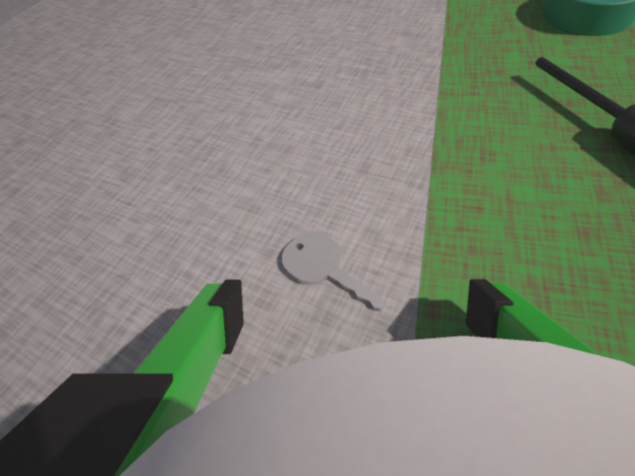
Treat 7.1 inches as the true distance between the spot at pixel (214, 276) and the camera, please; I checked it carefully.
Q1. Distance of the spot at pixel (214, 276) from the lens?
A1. 7.1 inches

